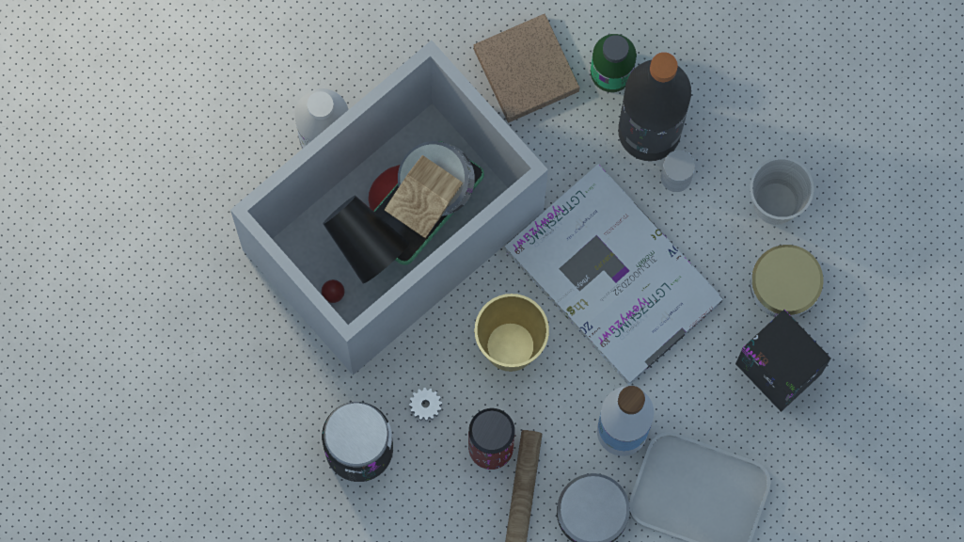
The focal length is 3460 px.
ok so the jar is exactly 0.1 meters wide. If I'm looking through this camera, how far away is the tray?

5.13 meters.

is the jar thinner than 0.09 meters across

No.

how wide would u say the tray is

0.19 meters.

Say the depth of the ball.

5.12 meters.

